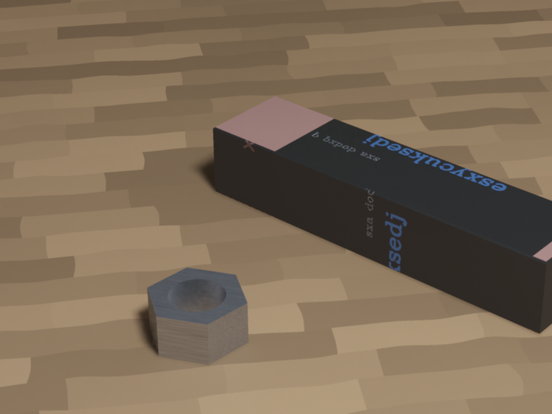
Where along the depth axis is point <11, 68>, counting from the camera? 0.851 m
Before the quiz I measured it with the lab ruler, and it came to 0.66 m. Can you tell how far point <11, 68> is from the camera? 0.66 m
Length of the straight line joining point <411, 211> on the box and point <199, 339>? 0.088 m
